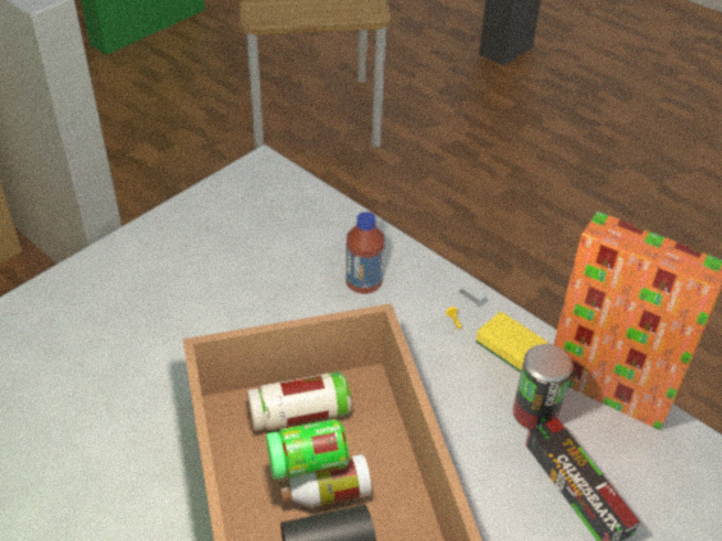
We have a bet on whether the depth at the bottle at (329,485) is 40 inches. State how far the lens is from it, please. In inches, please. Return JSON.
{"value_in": 47.4}

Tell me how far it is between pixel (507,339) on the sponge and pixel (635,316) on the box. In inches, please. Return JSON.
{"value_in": 9.3}

